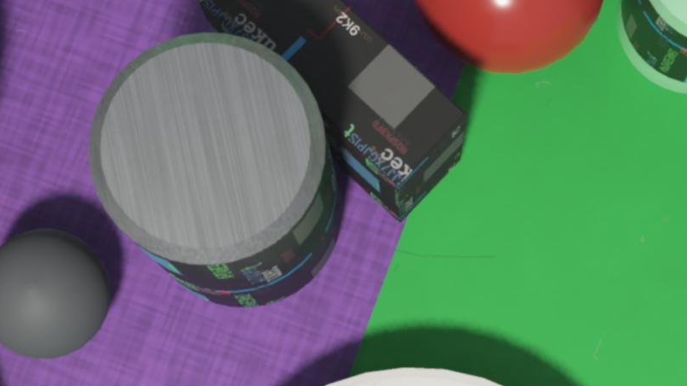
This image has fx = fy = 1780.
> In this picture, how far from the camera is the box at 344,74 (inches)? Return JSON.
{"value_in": 21.3}
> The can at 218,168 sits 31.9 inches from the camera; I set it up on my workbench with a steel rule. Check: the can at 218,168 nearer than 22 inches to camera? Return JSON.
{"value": false}
